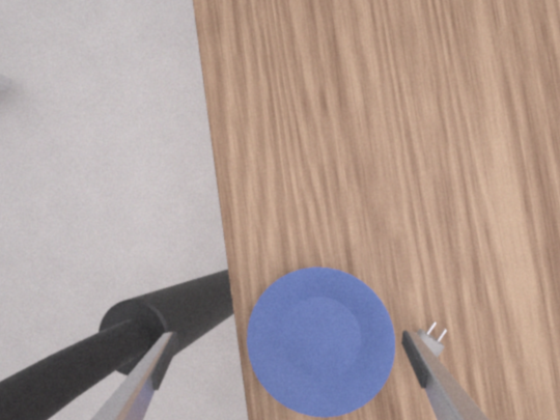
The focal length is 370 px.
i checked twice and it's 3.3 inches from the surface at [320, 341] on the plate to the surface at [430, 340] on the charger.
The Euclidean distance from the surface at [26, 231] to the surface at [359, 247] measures 37.1 inches.
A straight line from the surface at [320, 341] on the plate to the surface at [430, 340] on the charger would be 3.3 inches long.
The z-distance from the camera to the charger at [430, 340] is 10.5 inches.
